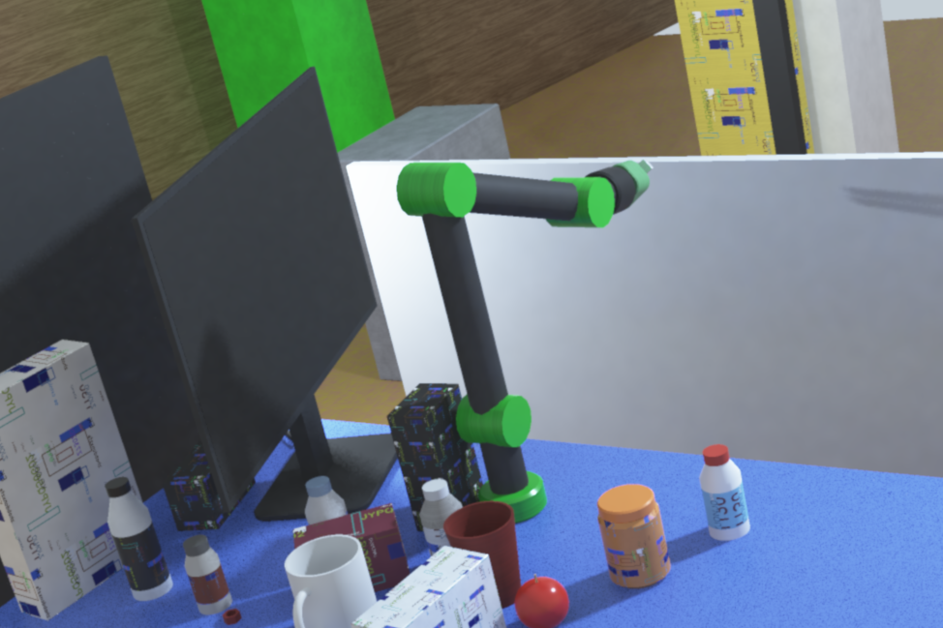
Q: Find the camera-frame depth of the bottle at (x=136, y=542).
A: I'd say 2.08 m.
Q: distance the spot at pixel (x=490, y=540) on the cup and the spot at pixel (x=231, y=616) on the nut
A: Roughly 0.36 m in a straight line.
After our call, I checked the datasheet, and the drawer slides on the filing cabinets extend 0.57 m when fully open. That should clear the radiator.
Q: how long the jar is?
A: It's 0.12 m long.
